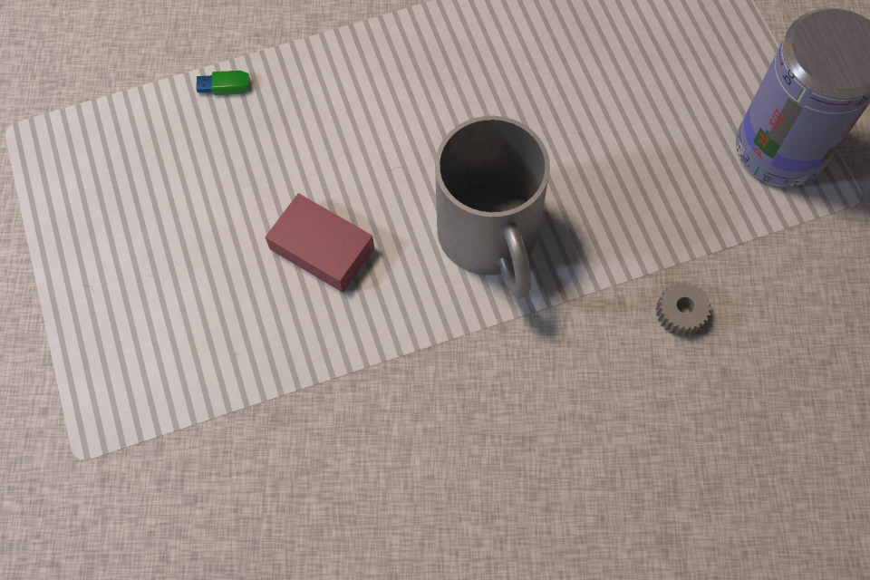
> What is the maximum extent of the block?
7 cm.
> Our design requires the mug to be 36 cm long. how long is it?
11 cm.
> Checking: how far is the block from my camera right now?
69 cm.
